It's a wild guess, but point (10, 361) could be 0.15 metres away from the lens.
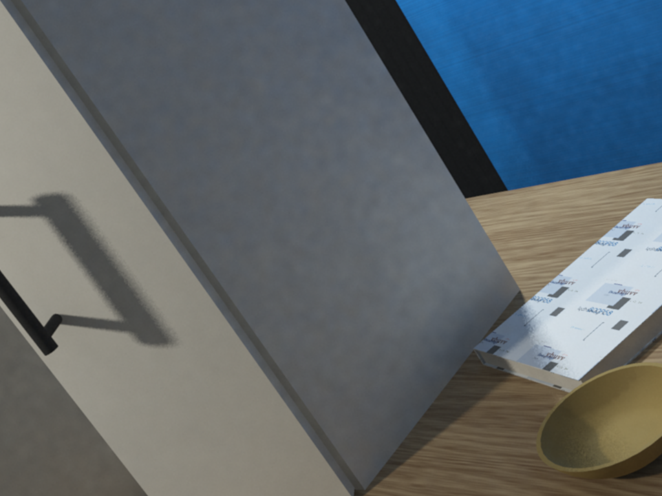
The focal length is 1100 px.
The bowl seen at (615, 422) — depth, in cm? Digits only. 68.9
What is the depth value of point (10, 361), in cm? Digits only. 91.9
